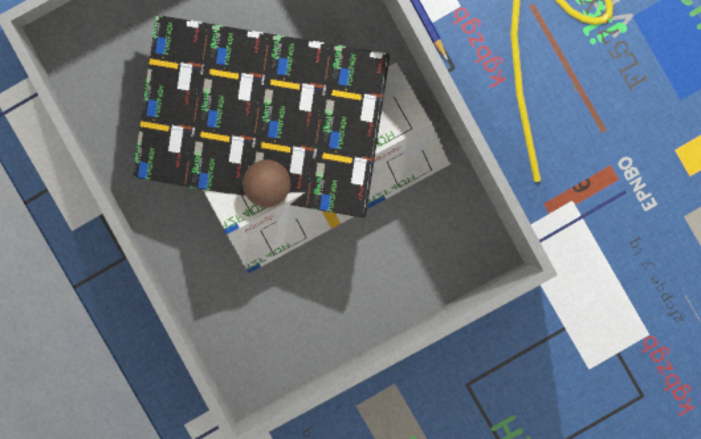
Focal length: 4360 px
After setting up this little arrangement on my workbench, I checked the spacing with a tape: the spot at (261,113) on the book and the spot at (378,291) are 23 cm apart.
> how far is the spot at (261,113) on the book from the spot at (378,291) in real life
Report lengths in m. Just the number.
0.23
